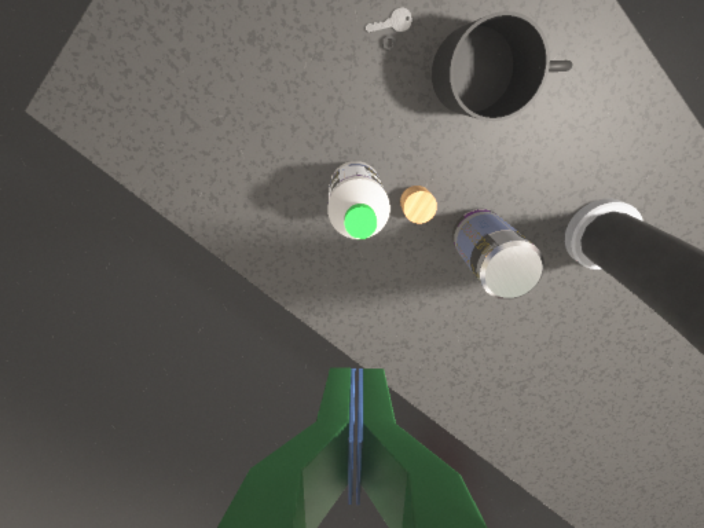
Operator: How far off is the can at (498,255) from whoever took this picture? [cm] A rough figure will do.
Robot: About 42cm from the camera.
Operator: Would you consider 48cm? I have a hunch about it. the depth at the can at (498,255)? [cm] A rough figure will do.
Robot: I'd say 42cm.
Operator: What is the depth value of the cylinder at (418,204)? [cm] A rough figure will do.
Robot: The cylinder at (418,204) sits about 49cm away.
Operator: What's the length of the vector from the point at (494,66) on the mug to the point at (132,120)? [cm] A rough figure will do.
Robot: Approximately 40cm.
